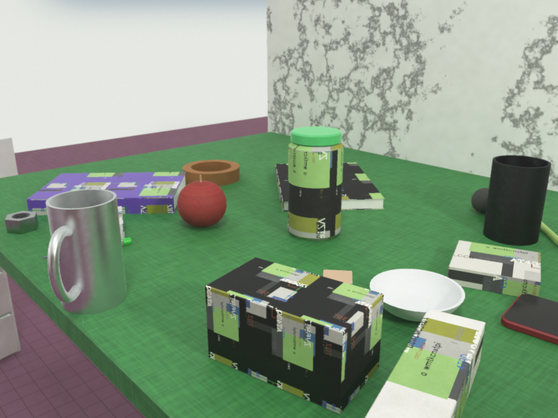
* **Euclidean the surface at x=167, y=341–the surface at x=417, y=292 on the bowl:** 26.4 cm
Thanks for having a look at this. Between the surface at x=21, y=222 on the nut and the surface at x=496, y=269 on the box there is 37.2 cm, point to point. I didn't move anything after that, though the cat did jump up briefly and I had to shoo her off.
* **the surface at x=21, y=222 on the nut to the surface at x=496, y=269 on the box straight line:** 37.2 cm
